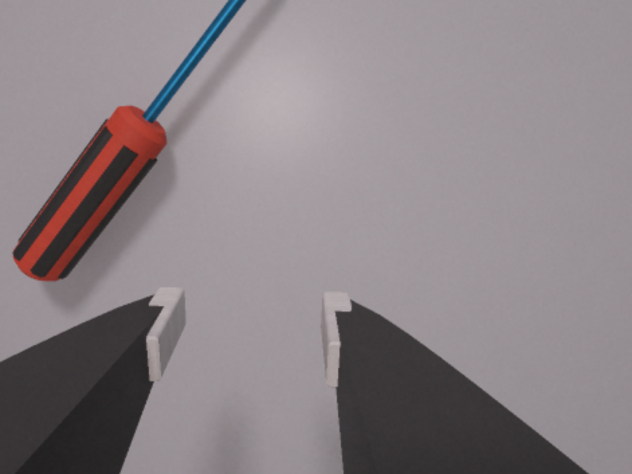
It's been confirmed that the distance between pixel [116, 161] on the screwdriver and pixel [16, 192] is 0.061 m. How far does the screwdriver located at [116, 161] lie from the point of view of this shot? 0.159 m.
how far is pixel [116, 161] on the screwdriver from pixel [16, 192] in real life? 0.061 m.
